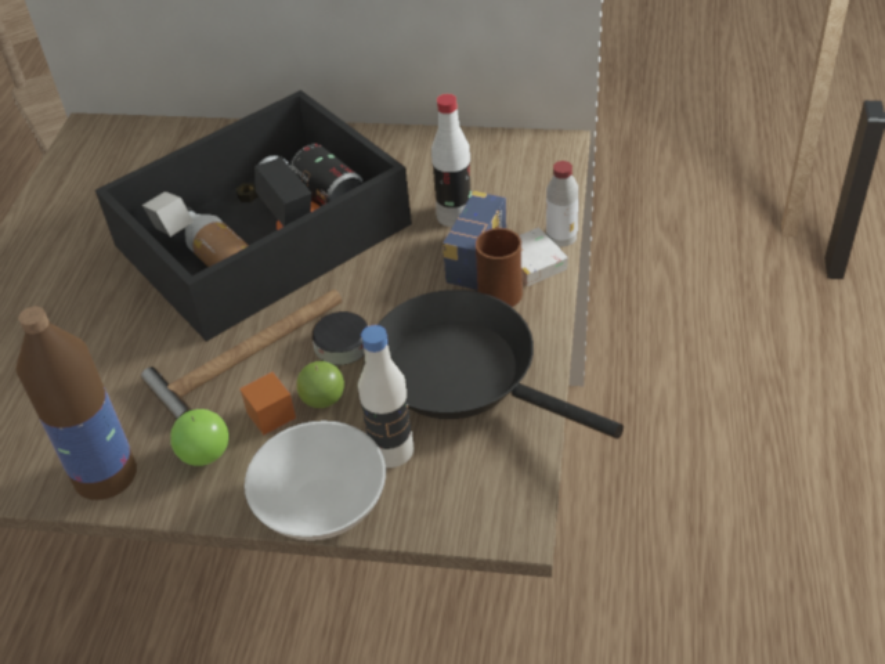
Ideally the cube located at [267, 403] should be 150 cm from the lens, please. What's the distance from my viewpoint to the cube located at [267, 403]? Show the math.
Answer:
True size ≈ 6.6 cm
Edges: (247, 413), (288, 393)
Apparent size = √((288 - 247)² + (413 - 393)²) = 46 px
Focal length ≈ 1120 px
Depth = focal length × true size / apparent size = 1120 × 6.6 / 46 = 160.7 cm
